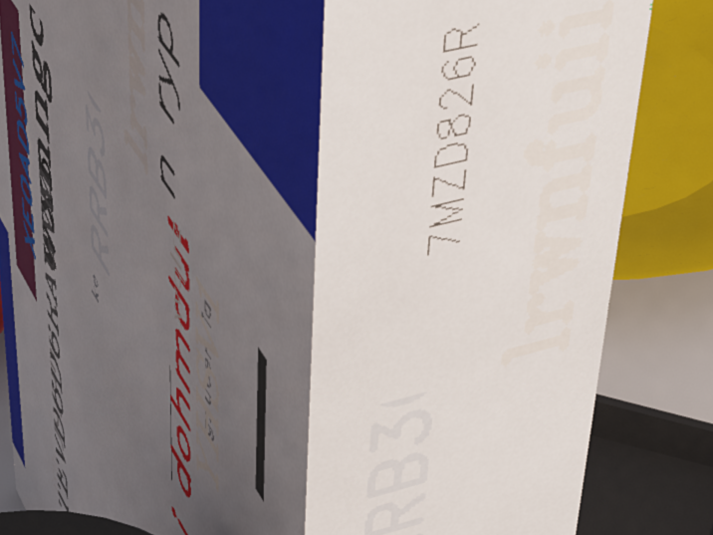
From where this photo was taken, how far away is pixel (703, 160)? 688 mm
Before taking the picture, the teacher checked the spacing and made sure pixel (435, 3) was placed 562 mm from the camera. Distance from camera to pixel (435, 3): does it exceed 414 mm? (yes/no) yes
